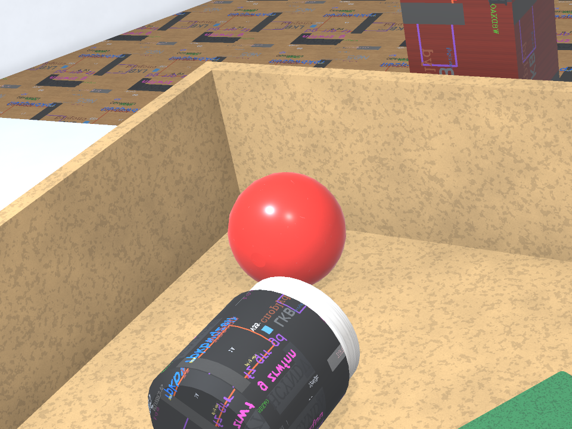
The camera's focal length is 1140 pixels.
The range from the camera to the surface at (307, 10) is 3.344m.
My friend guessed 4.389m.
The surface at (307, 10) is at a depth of 3.344m.
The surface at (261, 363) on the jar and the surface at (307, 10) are 2.87m apart.
